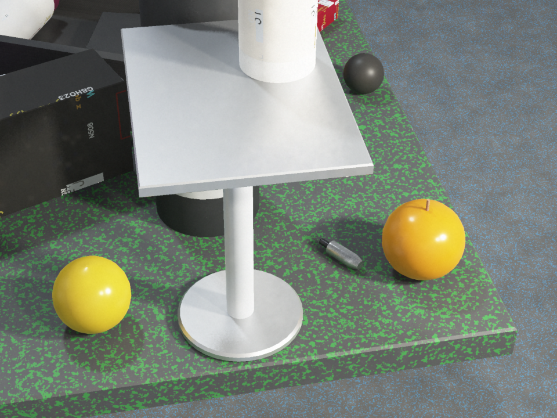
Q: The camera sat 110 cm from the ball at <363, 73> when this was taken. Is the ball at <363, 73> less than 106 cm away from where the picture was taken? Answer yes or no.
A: no
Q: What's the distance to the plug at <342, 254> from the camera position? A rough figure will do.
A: roughly 91 cm
